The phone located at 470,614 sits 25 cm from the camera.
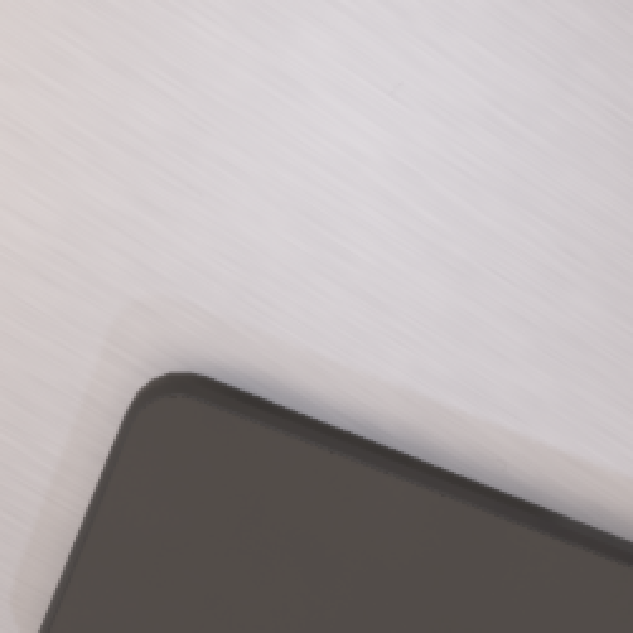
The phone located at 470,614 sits 25 cm from the camera.
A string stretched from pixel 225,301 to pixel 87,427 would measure 4 cm.
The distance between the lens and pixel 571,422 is 24 cm.
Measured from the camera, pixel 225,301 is 24 cm away.
